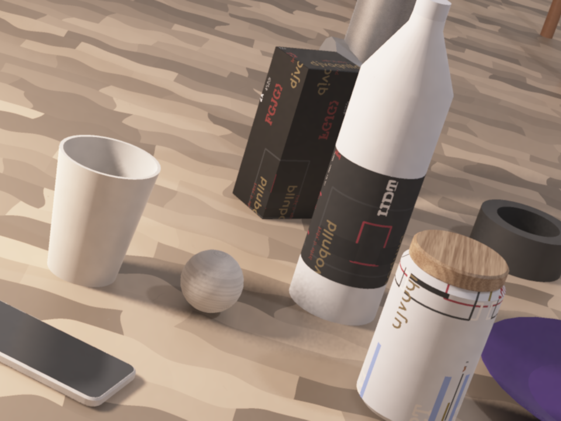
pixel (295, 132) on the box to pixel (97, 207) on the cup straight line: 33 cm
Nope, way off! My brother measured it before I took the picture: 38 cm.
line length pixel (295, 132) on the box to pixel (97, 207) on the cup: 38 cm
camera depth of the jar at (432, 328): 120 cm
